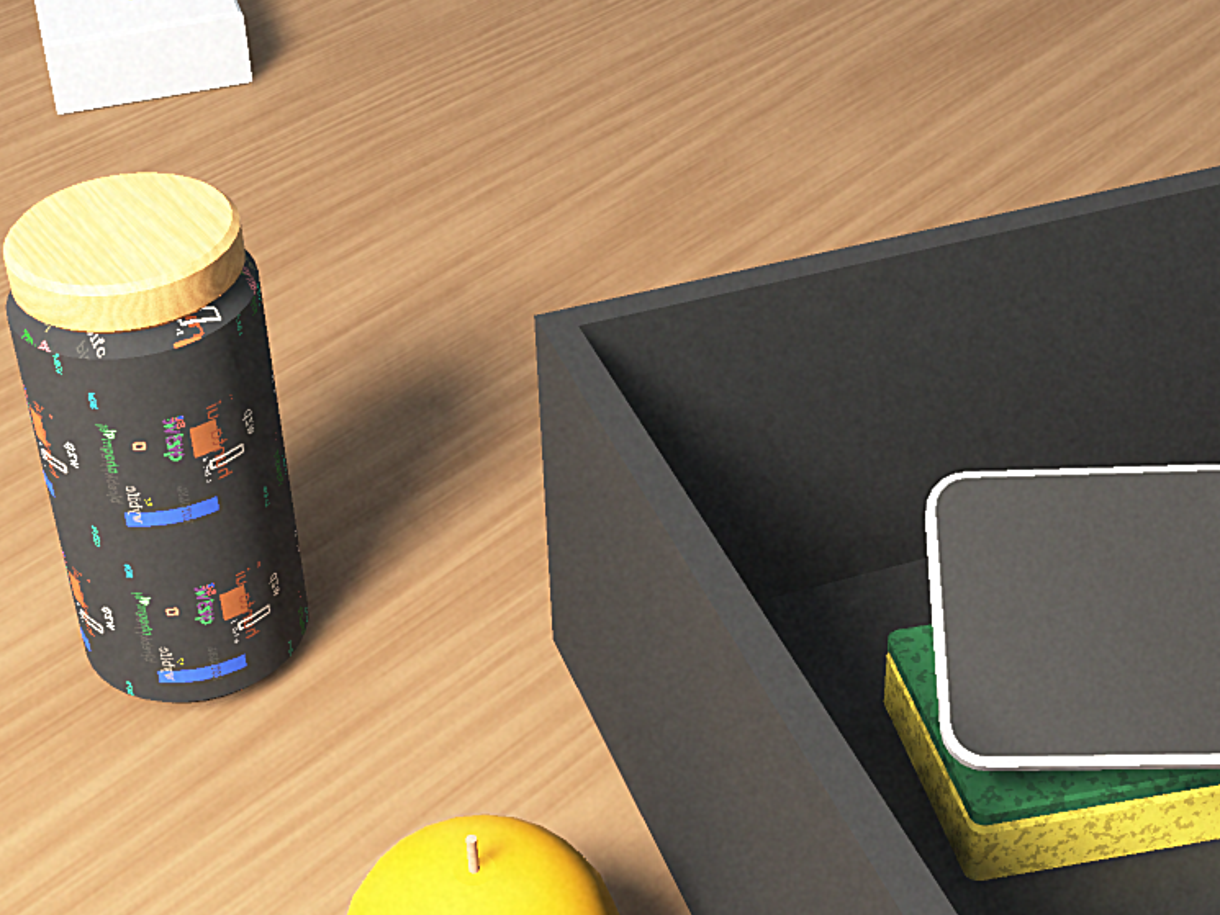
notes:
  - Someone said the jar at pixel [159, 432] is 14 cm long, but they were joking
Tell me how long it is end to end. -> 15.8 cm
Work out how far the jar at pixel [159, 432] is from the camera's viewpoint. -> 55.2 cm
